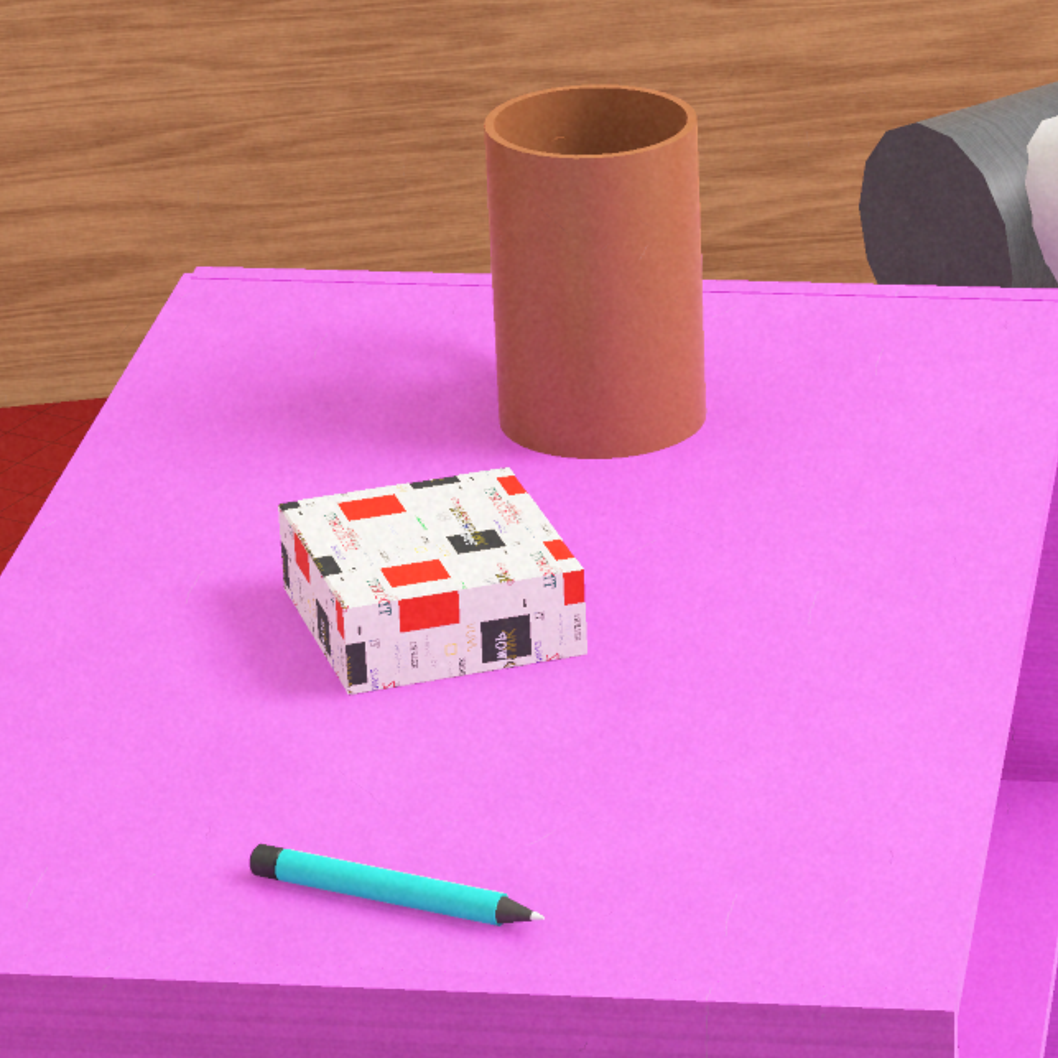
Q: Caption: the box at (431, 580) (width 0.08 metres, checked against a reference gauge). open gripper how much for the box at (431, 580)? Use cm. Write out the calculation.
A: Real size = 8.0 cm, as given
No estimate is needed, so the answer is 8.0 cm.
